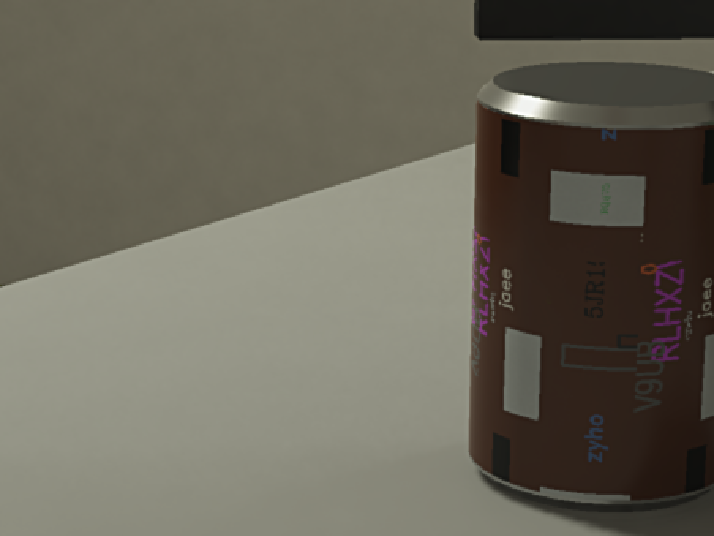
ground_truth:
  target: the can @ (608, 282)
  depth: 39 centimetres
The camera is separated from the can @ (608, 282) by 39 centimetres.
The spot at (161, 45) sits 269 centimetres from the camera.
